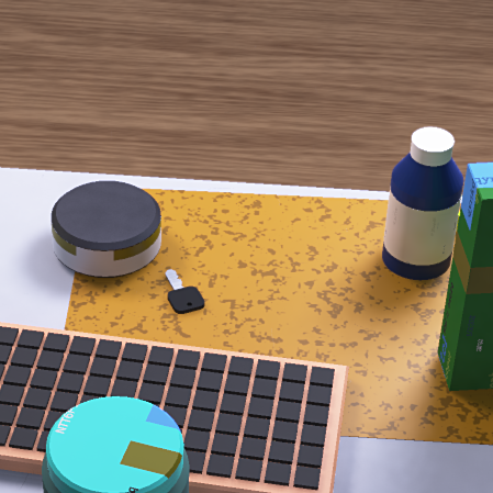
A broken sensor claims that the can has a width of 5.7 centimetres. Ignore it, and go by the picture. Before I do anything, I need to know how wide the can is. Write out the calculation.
Distance ≈ 117.3 cm
Opposite edges: (52, 228), (160, 228)
Size in the image = 160 − 52 = 108 px
Focal length ≈ 1540 px
Actual size = distance × size in the image / focal length = 117.3 × 108 / 1540 = 8.2 cm
